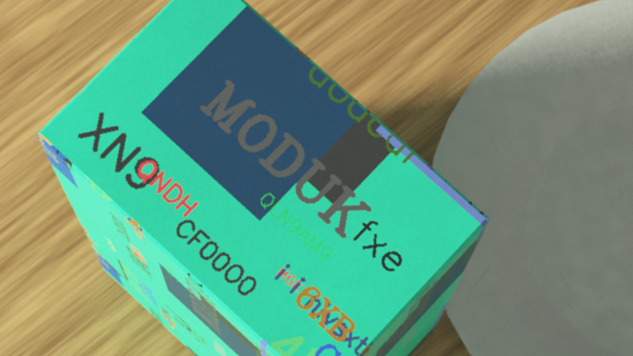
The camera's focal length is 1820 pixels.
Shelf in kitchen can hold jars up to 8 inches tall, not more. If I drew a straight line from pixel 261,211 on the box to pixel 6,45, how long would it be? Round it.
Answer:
In the real scene, pixel 261,211 on the box and pixel 6,45 are separated by 8 inches, point to point.
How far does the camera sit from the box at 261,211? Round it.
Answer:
In camera coordinates, the box at 261,211 has a depth of 17 inches.
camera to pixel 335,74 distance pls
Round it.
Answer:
Measured from the camera, pixel 335,74 is 24 inches away.
